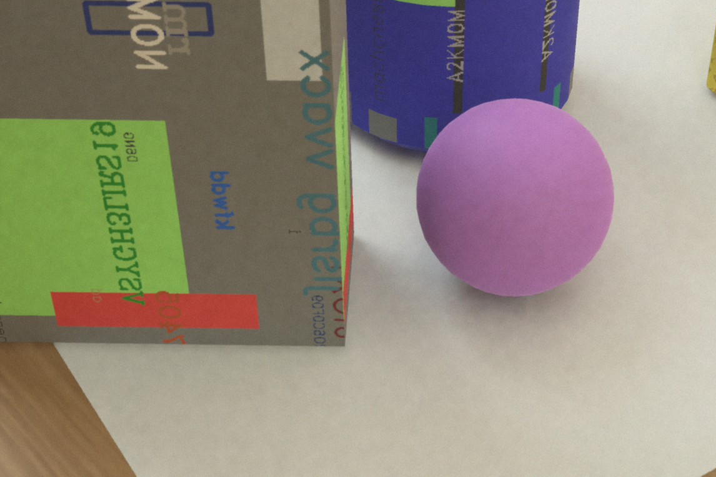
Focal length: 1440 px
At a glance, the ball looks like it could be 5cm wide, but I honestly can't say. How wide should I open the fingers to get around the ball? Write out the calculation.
Depth ≈ 32.4 cm
Edge pixels: (416, 197), (613, 197)
Apparent span = 613 - 416 = 197 px
True span = depth × apparent span / focal length = 32.4 × 197 / 1440 = 4.4 cm
